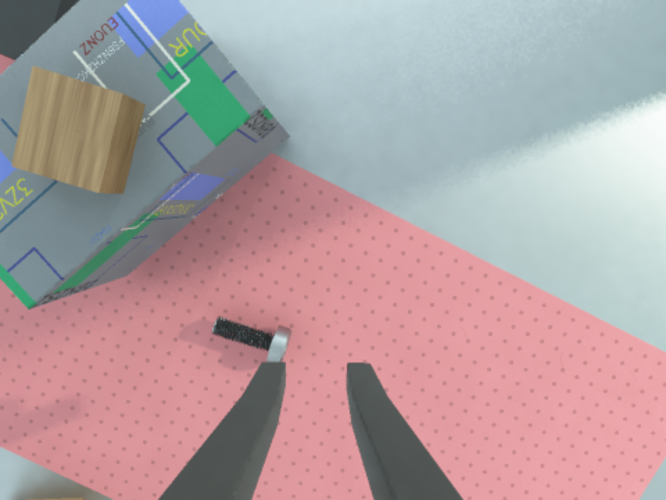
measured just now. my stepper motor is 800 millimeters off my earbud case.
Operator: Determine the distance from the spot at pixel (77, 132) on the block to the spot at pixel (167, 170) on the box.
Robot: About 32 millimeters.
